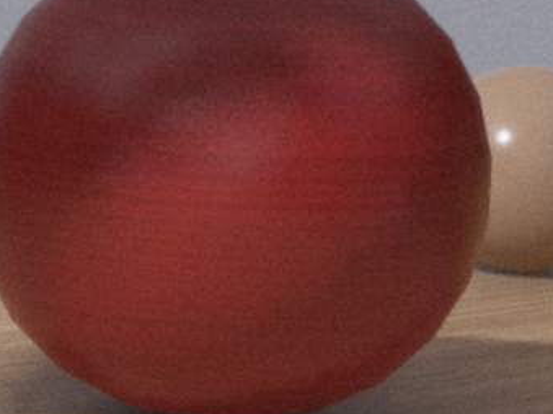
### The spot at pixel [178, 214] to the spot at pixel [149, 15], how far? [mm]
about 31 mm

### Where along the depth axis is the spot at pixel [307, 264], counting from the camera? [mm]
about 651 mm

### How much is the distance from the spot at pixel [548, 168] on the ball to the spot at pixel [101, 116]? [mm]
about 198 mm

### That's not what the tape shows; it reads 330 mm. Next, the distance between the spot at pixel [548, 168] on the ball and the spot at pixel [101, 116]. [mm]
330 mm

